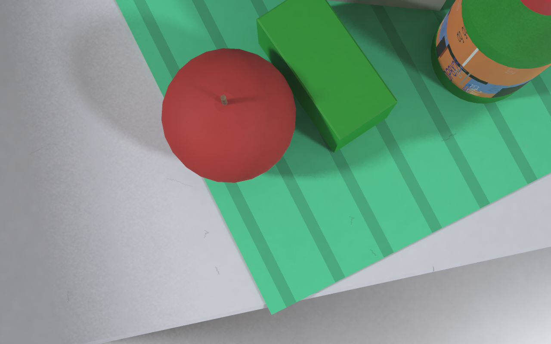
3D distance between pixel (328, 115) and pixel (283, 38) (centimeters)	4
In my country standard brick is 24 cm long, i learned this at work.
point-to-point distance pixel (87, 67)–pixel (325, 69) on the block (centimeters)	13
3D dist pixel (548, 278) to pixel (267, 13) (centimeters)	82
